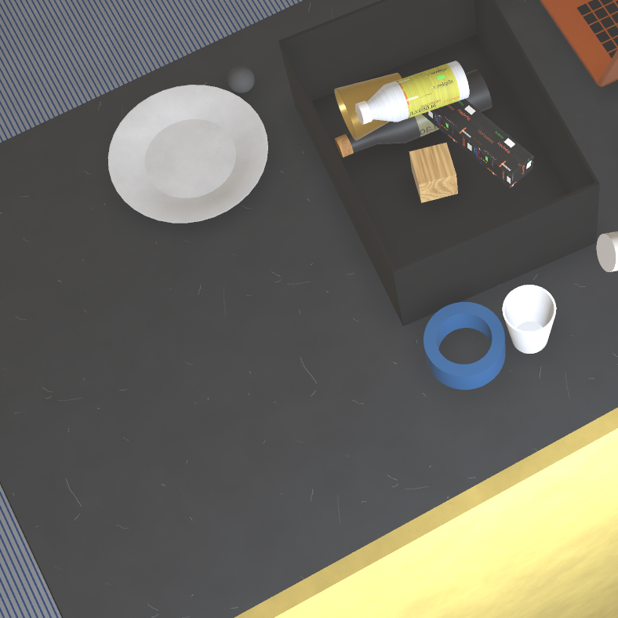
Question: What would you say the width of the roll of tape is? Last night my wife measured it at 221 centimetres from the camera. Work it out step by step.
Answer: Distance from the camera ≈ 221.0 cm (from the question)
Endpoints: (424, 345), (504, 345)
Size in the image = 504 − 424 = 80 px
Focal length ≈ 1640 px
Physical size = distance from the camera × size in the image / focal length = 221.0 × 80 / 1640 = 10.8 cm
